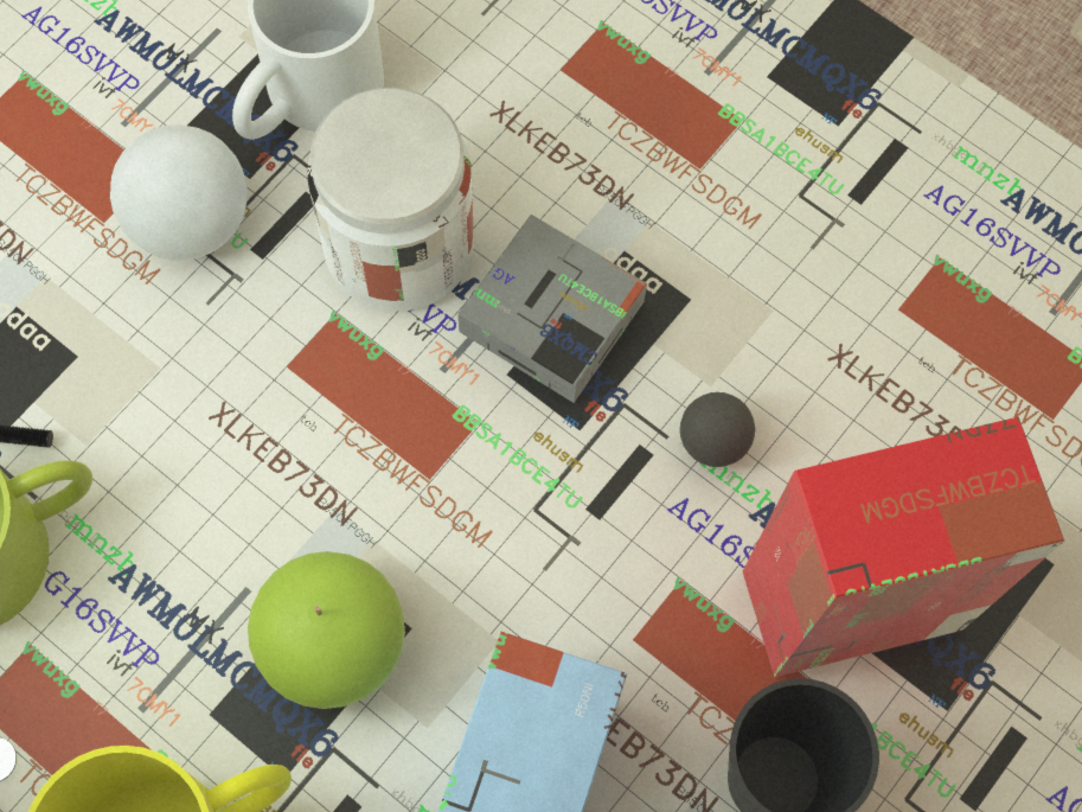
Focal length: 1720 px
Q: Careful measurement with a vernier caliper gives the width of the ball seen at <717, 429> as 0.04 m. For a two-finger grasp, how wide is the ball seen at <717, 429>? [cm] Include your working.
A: Physical size: about 4.0 cm (as stated)
So the width is 4.0 cm.
